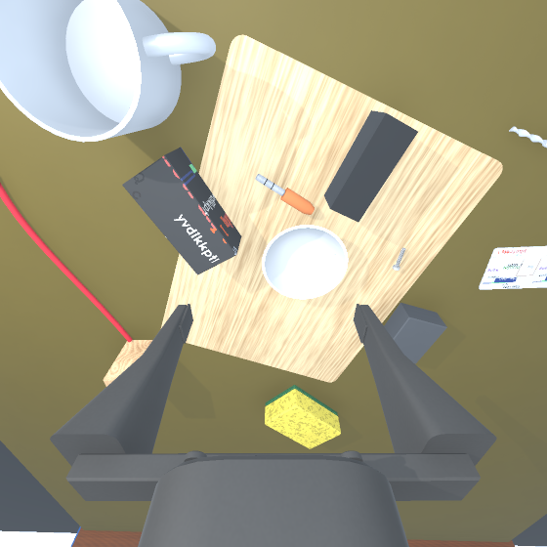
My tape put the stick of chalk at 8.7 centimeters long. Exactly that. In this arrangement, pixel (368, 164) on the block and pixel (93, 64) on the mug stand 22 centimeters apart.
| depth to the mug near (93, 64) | 21.2 centimeters |
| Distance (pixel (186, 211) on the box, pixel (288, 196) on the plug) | 9 centimeters |
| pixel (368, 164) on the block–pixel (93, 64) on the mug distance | 22 centimeters |
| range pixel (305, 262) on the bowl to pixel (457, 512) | 76.1 centimeters |
